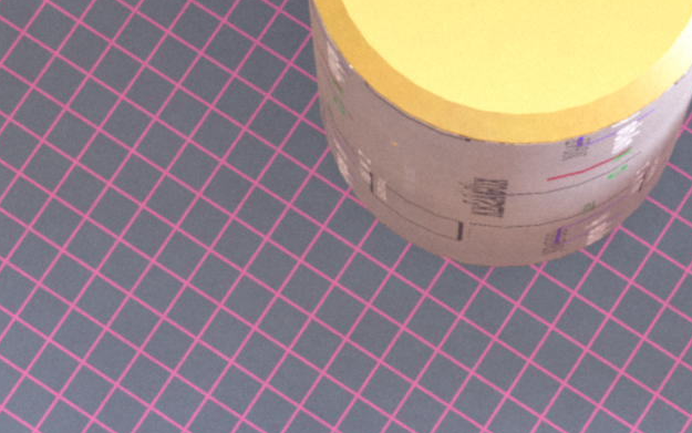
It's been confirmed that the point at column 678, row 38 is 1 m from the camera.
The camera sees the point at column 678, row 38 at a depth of 1 m.
